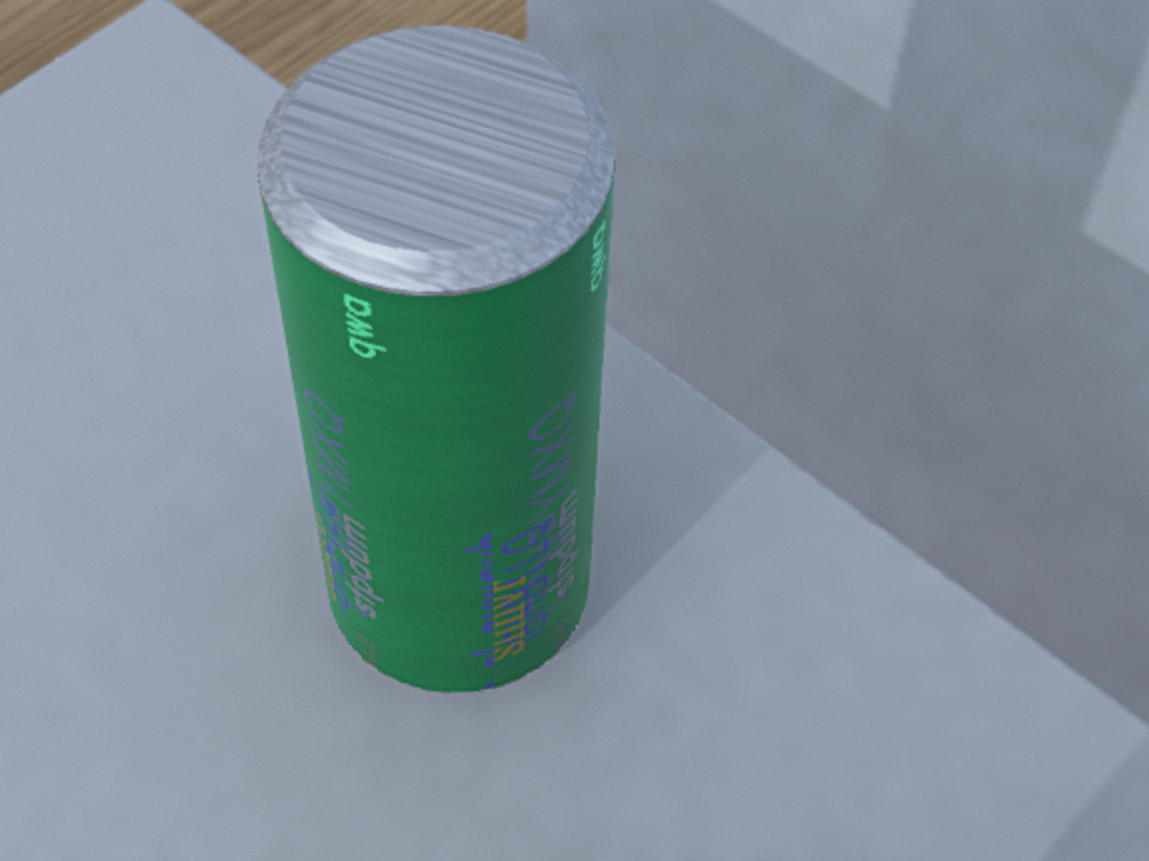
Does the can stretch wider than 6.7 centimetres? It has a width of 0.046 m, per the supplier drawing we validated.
no
